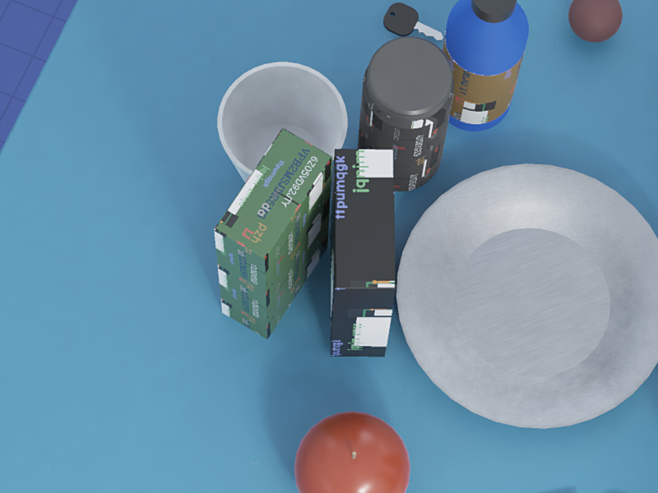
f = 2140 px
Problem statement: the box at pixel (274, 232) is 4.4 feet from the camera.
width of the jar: 0.2 feet.
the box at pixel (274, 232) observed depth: 4.4 feet.
